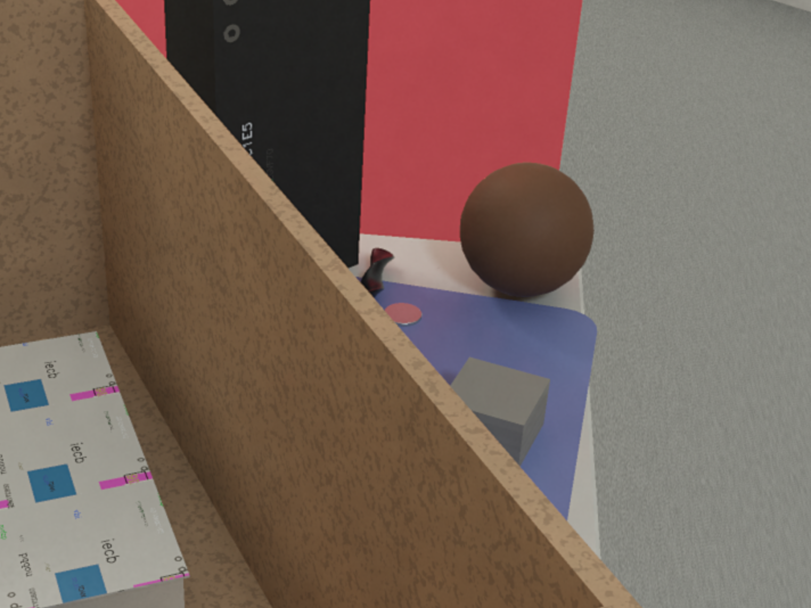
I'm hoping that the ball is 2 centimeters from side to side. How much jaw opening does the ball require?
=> Looks like 6.5 centimeters.
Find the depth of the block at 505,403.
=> 58.7 centimeters from the camera.
